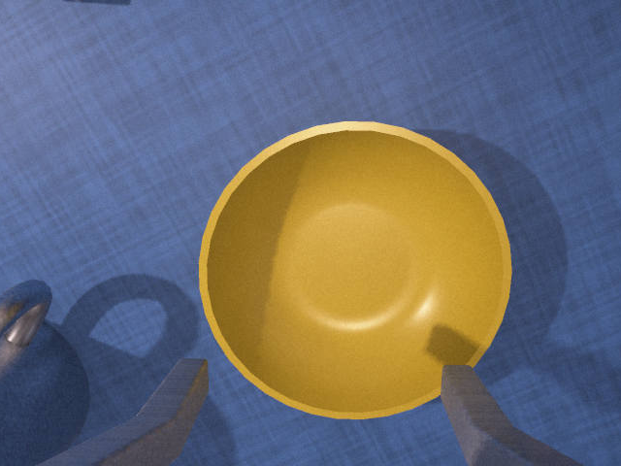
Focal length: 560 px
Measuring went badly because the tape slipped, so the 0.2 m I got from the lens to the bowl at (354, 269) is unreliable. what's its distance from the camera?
0.229 m.

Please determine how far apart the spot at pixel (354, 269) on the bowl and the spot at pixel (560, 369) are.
0.101 m.

